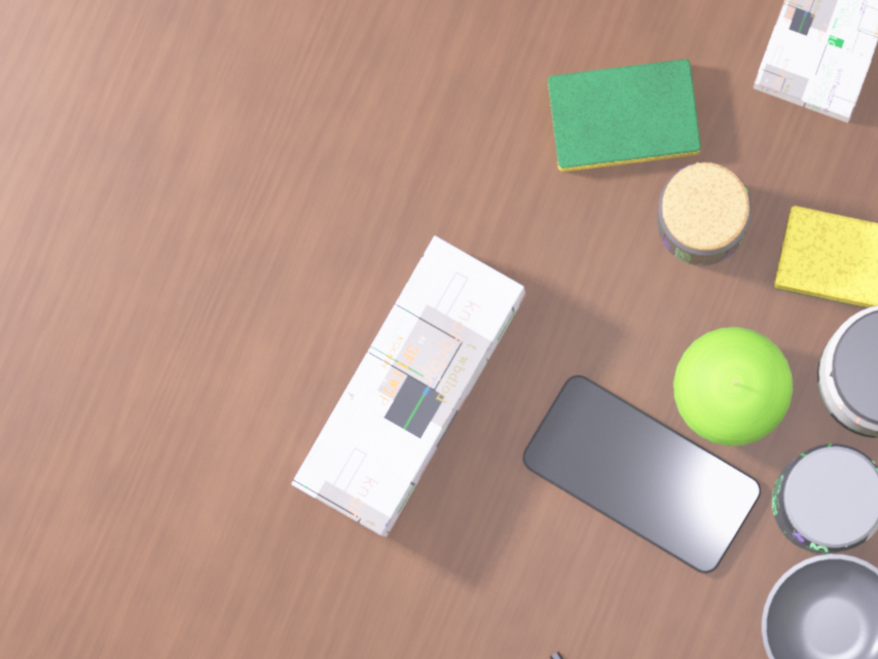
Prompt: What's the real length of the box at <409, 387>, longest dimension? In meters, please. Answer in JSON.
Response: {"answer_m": 0.19}

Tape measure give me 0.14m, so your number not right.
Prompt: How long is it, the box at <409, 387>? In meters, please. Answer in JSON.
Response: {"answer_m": 0.14}

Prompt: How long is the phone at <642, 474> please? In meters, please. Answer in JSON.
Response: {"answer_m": 0.11}

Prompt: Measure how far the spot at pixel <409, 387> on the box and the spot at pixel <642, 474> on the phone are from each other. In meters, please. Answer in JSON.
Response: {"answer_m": 0.13}

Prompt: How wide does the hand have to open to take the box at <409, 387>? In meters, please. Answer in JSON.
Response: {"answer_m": 0.05}

